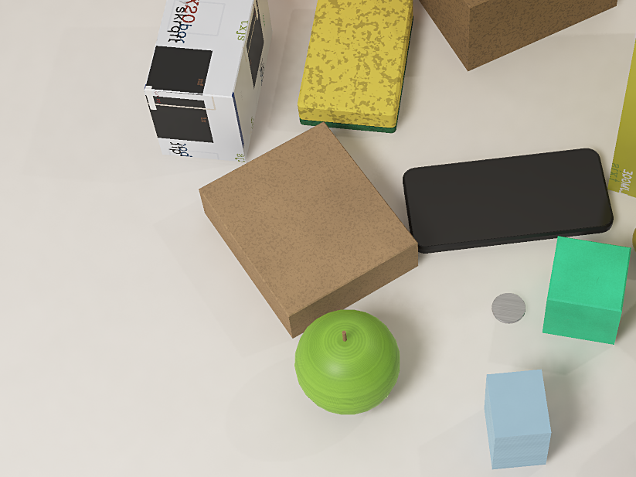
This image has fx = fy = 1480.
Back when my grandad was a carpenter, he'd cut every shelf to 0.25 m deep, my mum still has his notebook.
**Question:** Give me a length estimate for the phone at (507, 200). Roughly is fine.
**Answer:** About 0.14 m.

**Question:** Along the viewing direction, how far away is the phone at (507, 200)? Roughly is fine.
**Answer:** About 1.04 m.

